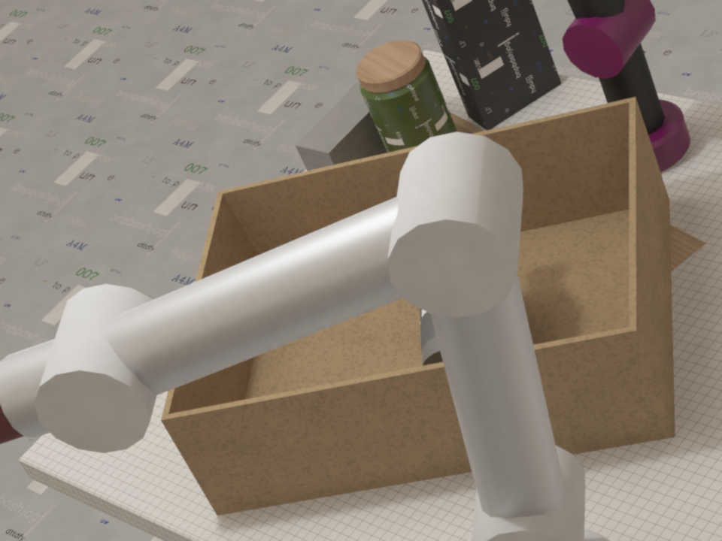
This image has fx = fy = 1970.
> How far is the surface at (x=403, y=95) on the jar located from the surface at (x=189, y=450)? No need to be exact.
About 0.4 m.
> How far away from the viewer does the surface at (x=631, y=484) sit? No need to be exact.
About 1.5 m.
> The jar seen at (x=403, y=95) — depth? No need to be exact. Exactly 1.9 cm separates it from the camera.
It looks closer to 1.9 m, so I'd double-check that 1.9 cm.
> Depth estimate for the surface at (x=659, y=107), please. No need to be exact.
About 1.8 m.
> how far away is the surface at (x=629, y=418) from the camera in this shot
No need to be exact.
About 1.6 m.
